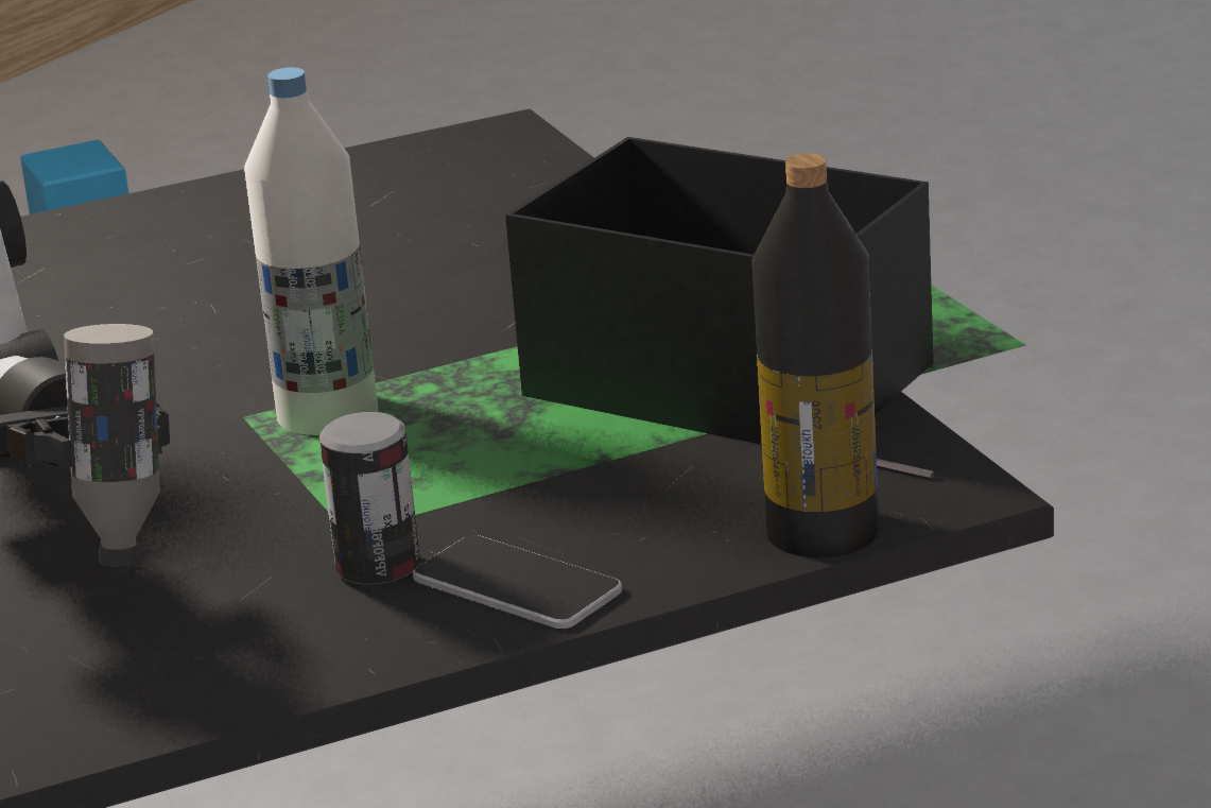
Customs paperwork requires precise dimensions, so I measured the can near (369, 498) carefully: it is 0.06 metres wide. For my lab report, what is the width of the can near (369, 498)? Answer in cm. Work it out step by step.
Actual size ≈ 6.0 cm, as given
There's nothing to calculate: the width is 6.0 cm.
